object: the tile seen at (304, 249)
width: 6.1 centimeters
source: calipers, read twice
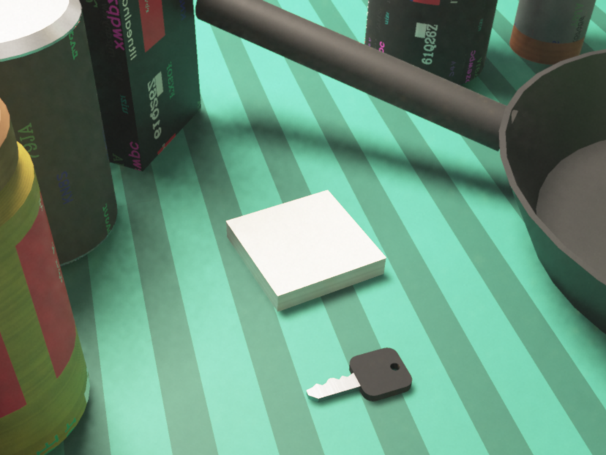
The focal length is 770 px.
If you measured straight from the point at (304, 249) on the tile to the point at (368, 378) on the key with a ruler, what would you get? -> 7.9 centimeters.
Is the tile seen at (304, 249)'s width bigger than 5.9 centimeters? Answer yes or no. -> Yes.
